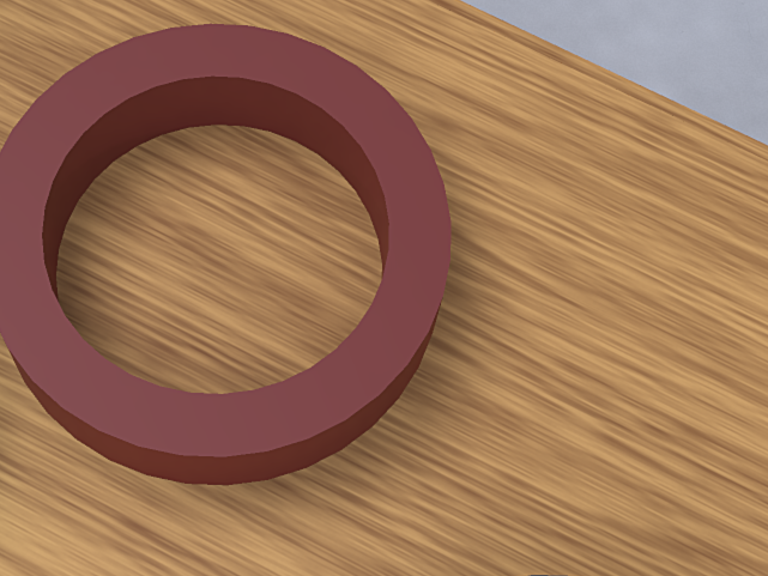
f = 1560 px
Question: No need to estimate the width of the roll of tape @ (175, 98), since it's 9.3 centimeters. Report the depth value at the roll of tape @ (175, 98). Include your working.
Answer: Physical size ≈ 9.3 cm (your figure)
Edges: (11, 353), (429, 149)
Size in the image = √((429 − 11)² + (353 − 149)²) = 465 px
Distance = focal length × physical size ÷ size in the image = 1560 × 9.3 ÷ 465 = 31.2 cm
